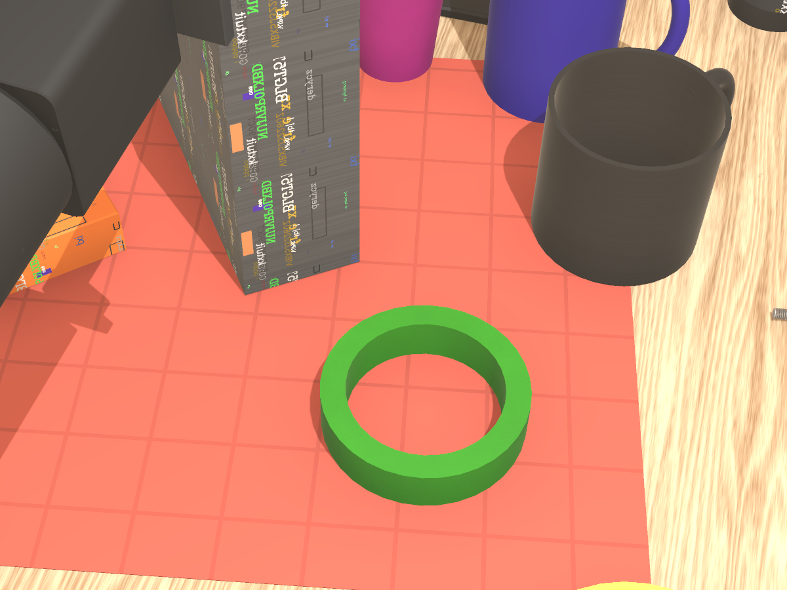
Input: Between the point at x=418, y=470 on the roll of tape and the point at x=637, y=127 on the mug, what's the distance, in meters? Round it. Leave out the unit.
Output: 0.25
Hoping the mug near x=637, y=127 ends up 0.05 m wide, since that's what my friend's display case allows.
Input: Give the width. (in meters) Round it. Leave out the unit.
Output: 0.09
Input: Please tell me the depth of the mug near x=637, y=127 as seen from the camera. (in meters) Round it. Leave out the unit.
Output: 0.72
